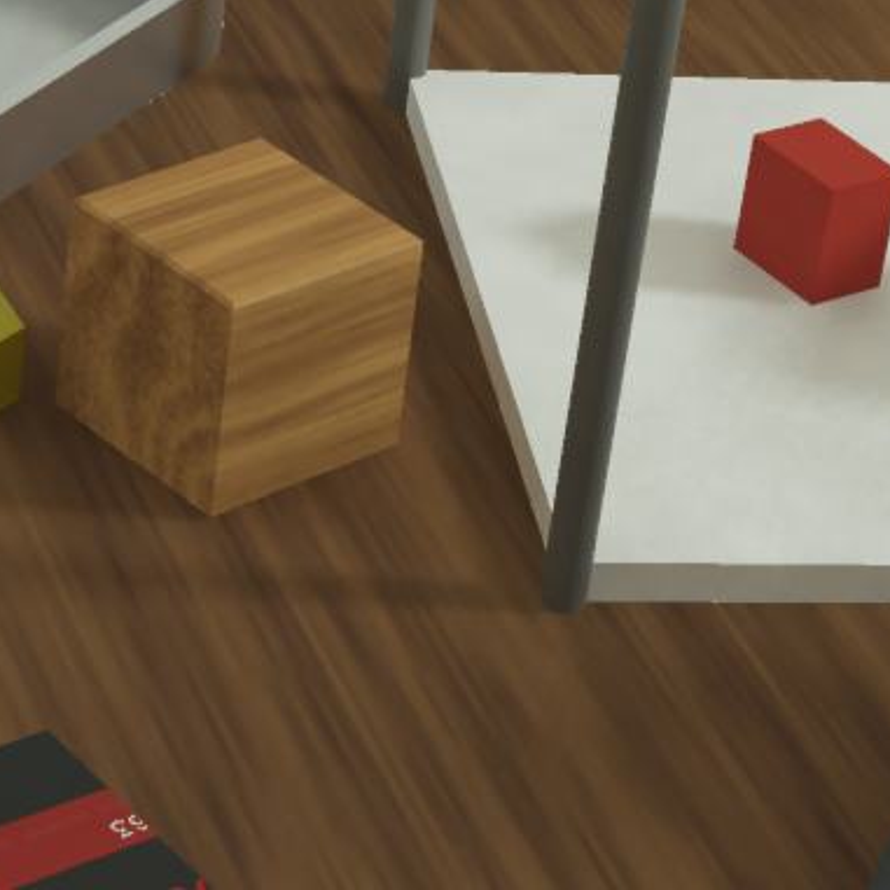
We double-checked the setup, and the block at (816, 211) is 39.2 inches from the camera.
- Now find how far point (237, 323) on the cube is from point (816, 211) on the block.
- 6.9 inches
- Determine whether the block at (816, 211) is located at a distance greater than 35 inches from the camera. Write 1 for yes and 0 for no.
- 1
